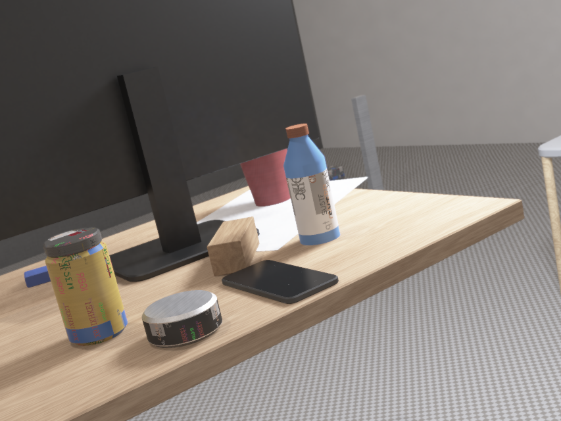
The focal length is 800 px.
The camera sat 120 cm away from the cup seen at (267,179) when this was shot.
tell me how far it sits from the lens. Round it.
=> 120 cm
